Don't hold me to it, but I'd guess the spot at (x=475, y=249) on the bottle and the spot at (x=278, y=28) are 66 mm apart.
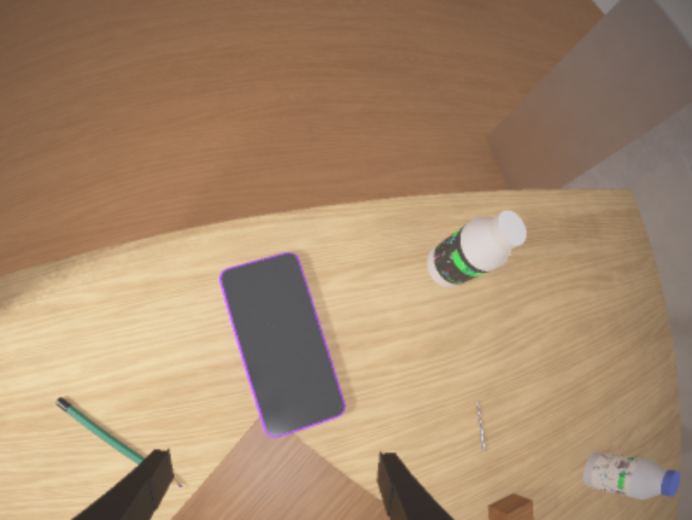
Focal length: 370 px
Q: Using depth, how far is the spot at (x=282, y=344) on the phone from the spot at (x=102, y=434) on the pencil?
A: About 182 mm, straight-line.
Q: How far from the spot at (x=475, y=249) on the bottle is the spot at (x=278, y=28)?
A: My estimate is 1720 mm.
